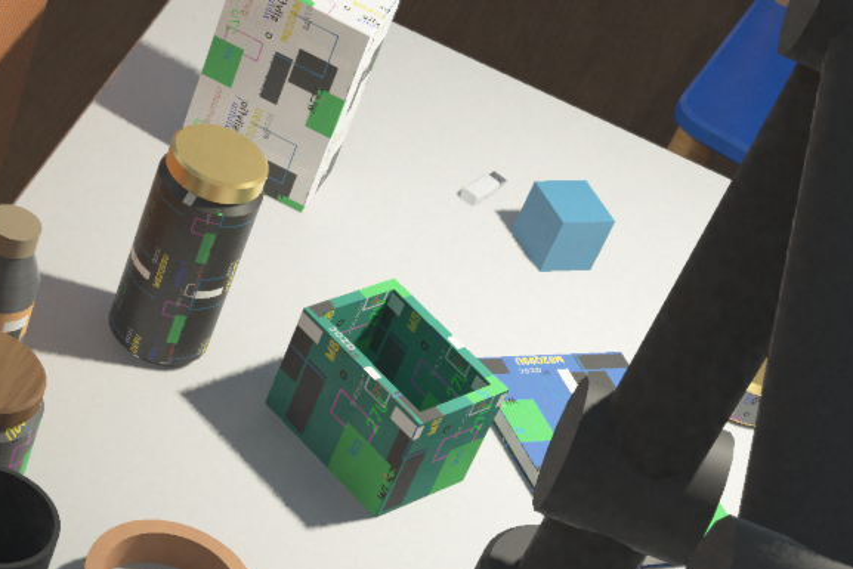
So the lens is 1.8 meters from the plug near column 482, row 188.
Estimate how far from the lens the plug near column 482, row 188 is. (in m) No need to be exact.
The camera is 1.8 meters from the plug near column 482, row 188.
